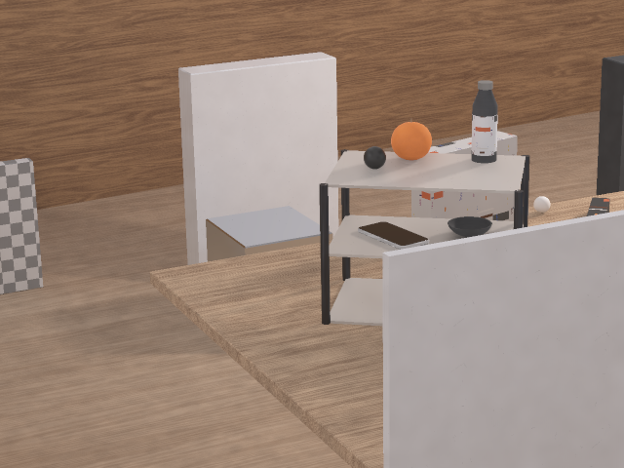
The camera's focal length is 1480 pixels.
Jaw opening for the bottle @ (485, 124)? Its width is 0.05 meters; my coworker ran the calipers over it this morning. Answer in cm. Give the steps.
Actual span ≈ 5.0 cm (given)
Answer: 5.0 cm
